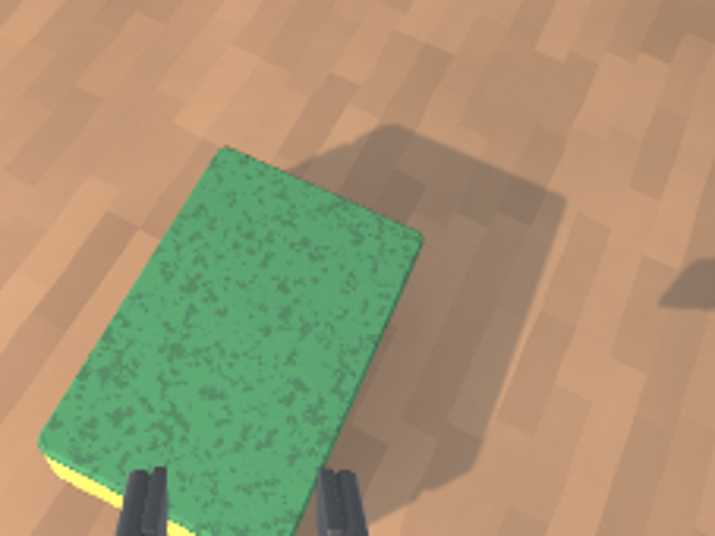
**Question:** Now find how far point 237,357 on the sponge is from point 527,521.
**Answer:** about 8.3 cm

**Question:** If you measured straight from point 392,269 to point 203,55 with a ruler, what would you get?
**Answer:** about 10.2 cm

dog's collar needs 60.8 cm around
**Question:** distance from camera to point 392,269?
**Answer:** about 19.1 cm

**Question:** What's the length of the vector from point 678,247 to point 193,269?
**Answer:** about 14.5 cm

